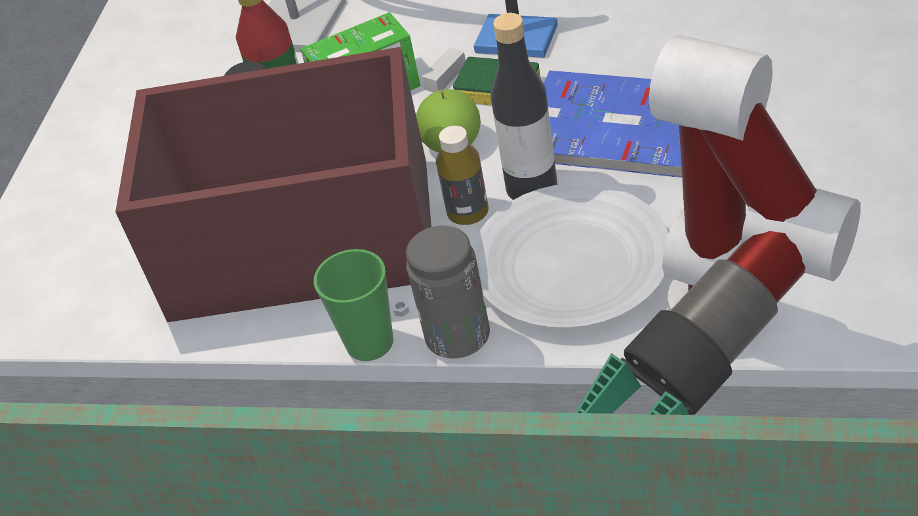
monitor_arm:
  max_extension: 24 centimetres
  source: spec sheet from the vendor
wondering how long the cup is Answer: 12 centimetres
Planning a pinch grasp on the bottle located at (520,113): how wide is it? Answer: 6 centimetres
